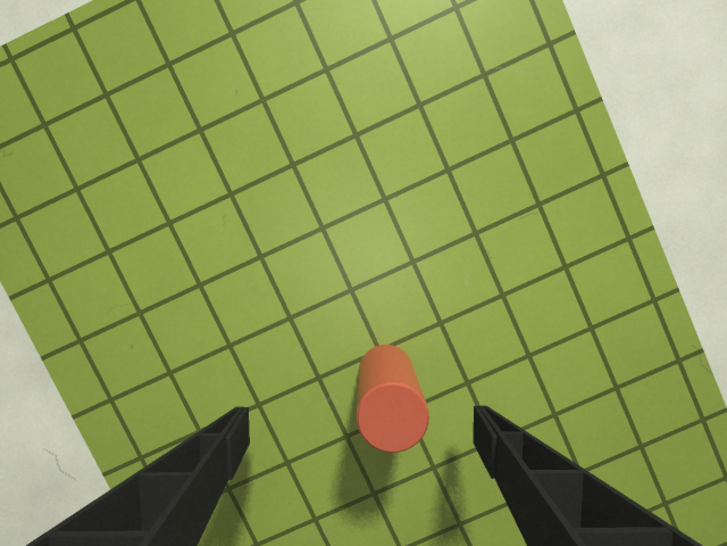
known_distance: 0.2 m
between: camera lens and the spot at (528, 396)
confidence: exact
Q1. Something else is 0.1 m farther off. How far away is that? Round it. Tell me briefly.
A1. That comes to 0.3 m.

